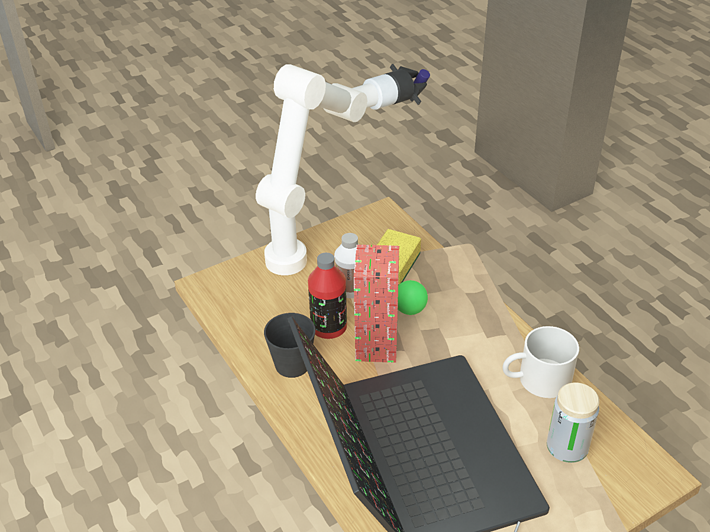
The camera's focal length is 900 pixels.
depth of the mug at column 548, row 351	1.6 m
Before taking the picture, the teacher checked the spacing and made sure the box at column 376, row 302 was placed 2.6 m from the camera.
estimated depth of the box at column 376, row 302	2.6 m
